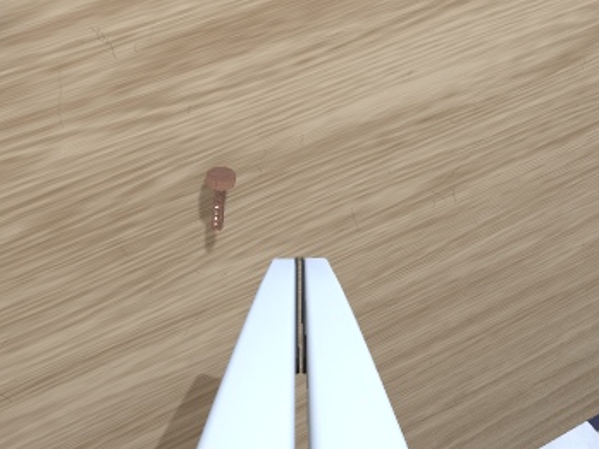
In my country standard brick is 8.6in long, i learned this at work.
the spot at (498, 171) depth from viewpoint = 8.2in
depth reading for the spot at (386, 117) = 6.5in
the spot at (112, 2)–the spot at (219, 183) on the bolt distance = 2.4in
